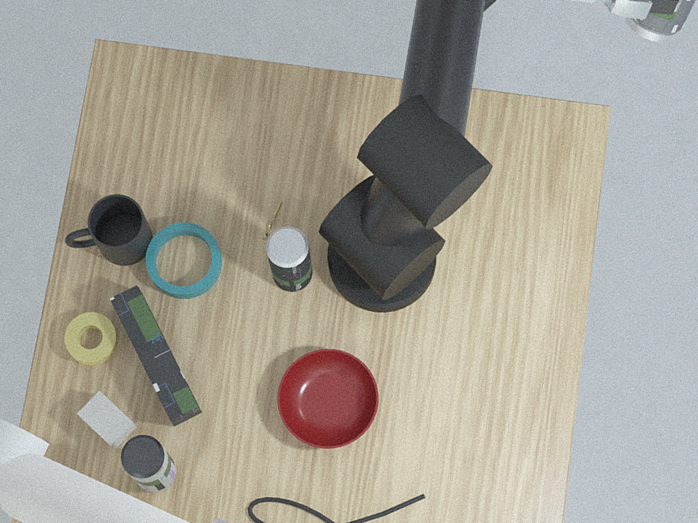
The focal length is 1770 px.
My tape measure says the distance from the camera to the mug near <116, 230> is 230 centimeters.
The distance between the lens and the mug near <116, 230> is 230 centimeters.
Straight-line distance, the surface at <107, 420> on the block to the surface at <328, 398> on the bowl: 28 centimeters.
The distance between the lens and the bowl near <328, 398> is 224 centimeters.
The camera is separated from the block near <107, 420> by 220 centimeters.
